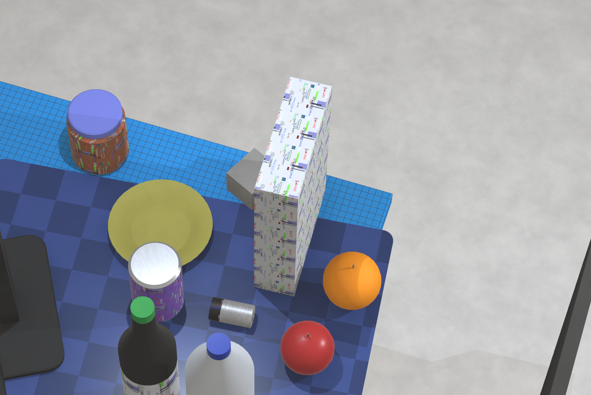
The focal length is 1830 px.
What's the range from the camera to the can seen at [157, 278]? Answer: 8.3 feet.
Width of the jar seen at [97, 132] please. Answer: 0.3 feet.
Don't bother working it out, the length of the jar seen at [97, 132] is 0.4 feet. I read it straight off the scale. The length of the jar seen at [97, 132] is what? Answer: 0.4 feet.
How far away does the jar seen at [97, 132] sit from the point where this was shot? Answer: 8.1 feet.
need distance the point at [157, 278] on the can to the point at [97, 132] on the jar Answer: 0.8 feet.
